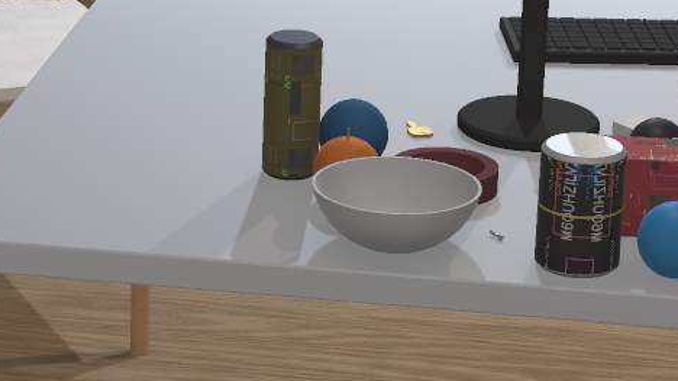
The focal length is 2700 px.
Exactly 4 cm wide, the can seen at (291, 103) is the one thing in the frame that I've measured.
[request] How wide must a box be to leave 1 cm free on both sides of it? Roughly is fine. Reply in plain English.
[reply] That comes to 6 cm.
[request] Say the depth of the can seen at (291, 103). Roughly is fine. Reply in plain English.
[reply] The range from the camera to the can seen at (291, 103) is 196 cm.
